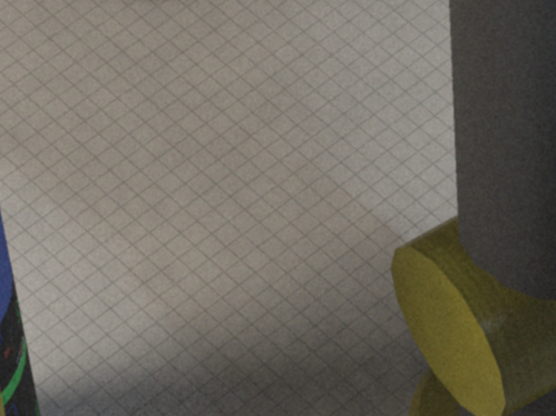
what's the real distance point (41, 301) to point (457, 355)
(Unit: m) Approximately 0.247 m.
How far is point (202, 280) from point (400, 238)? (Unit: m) Approximately 0.09 m.
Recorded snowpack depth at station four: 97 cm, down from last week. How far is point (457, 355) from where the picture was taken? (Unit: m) Approximately 1.237 m.
